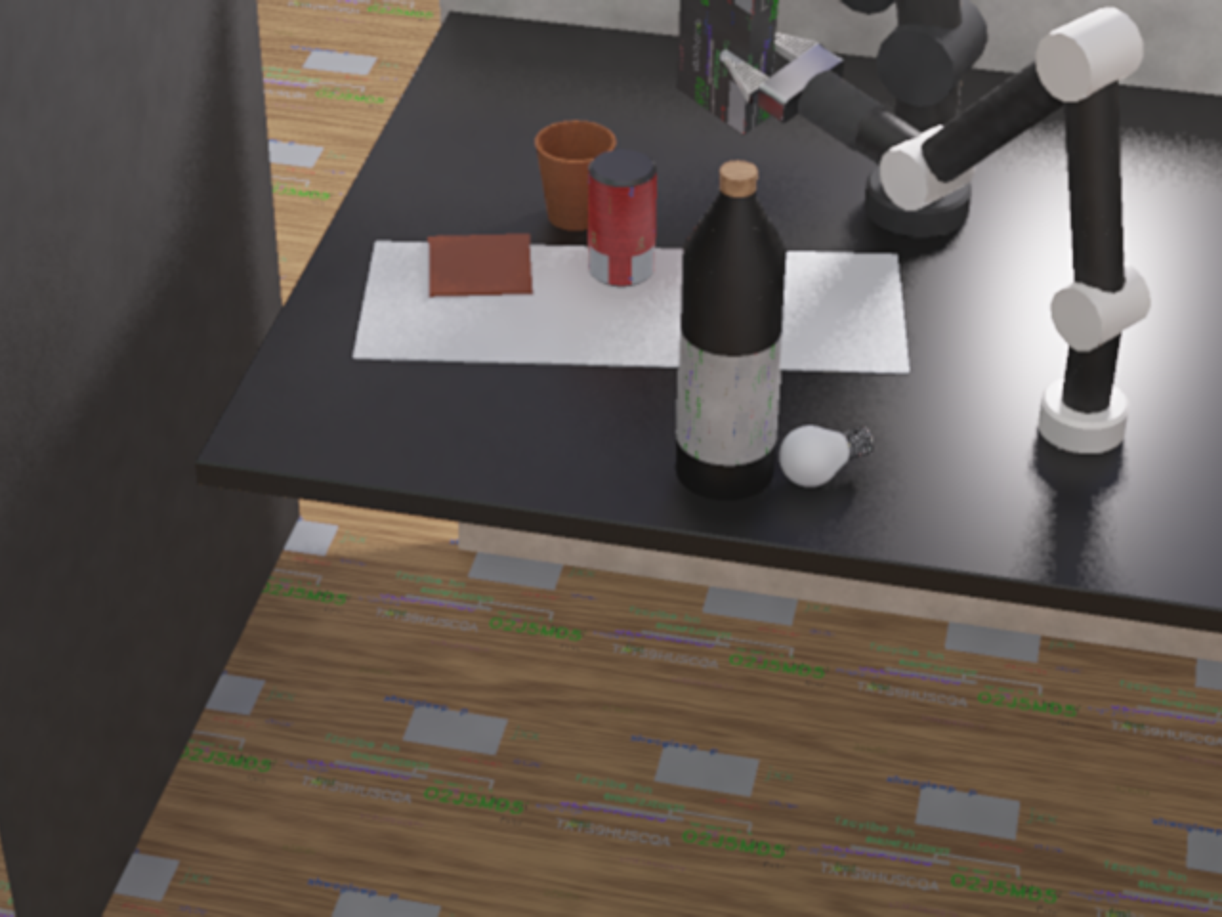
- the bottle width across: 0.09 meters
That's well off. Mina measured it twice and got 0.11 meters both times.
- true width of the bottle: 0.11 meters
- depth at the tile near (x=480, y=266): 3.24 meters
